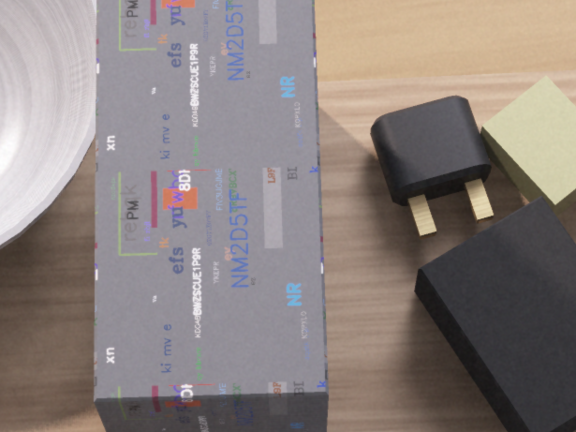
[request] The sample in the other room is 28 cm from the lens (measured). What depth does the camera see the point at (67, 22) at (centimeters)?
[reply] 72
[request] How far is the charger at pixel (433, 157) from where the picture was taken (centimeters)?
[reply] 70.4
